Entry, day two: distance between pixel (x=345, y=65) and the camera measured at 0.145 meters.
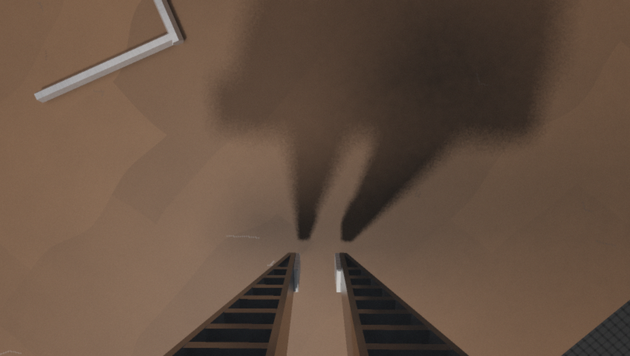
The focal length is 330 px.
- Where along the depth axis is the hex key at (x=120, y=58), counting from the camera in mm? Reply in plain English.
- The depth is 144 millimeters.
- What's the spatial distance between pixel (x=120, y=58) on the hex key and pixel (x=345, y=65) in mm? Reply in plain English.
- Straight line: 97 millimeters.
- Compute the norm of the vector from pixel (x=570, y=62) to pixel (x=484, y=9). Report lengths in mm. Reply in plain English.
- 43 millimeters
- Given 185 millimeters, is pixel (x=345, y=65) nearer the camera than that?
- yep
